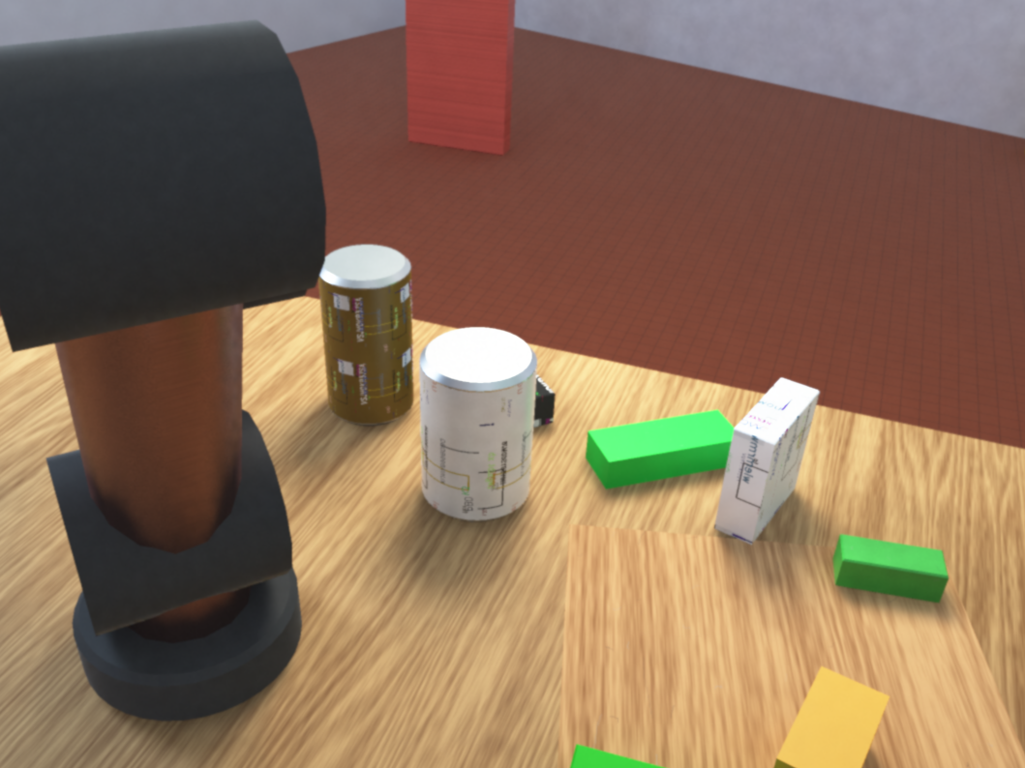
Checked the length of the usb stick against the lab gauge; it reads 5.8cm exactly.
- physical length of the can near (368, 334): 13.2cm
